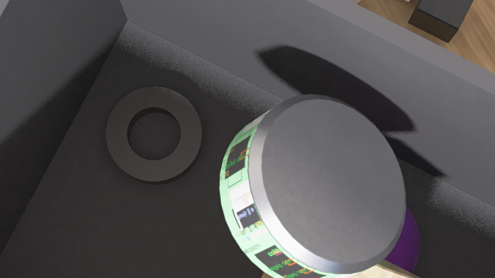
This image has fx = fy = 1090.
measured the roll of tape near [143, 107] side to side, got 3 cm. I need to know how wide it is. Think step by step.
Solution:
Actual size = 3.0 cm (given)
There's nothing to calculate: the width is 3.0 cm.
